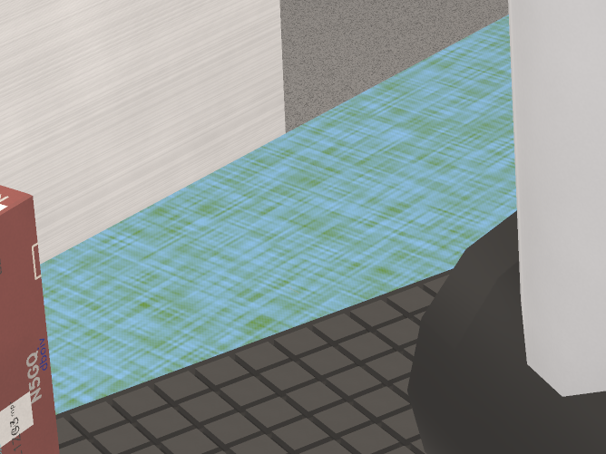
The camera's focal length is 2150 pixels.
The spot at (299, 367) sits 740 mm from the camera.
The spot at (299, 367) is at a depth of 740 mm.
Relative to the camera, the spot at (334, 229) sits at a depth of 859 mm.
